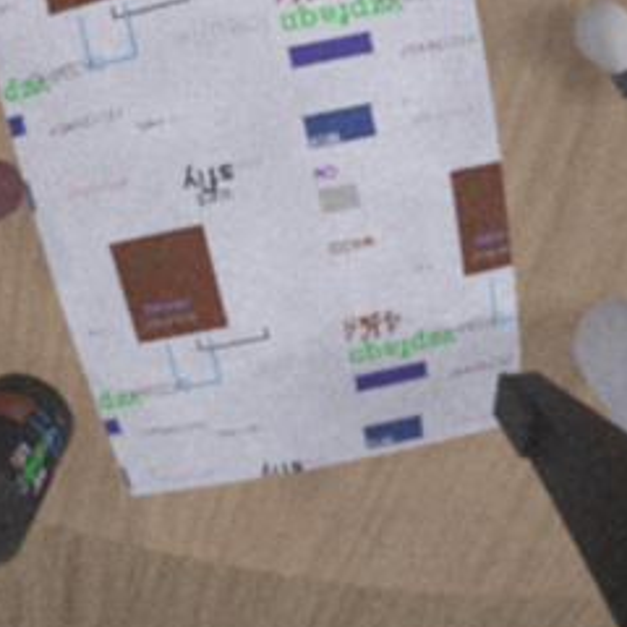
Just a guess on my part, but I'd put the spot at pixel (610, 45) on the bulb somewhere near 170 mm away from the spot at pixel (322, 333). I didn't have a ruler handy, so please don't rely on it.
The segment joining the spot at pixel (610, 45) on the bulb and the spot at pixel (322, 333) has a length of 180 mm.
